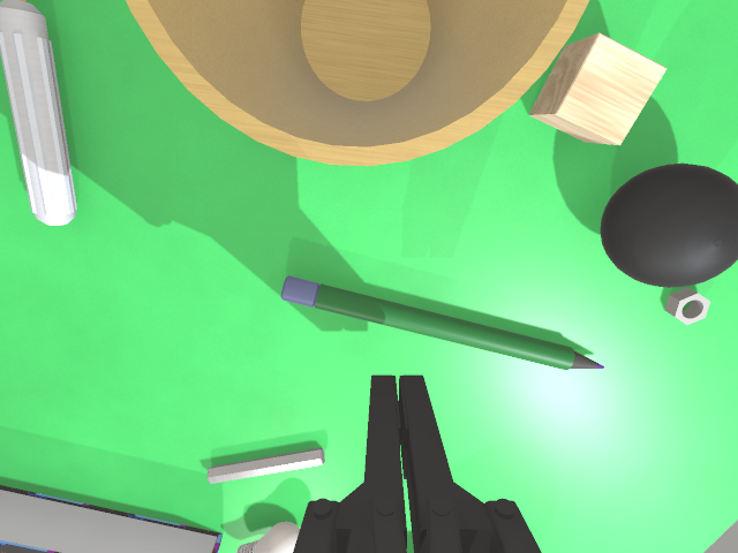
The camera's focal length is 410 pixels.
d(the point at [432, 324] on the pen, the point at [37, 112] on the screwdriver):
6.4 inches
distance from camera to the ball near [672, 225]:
5 inches
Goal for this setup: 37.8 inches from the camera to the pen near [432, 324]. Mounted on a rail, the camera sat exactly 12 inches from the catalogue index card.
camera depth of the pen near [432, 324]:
6.8 inches
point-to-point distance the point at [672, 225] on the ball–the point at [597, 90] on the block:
1.9 inches
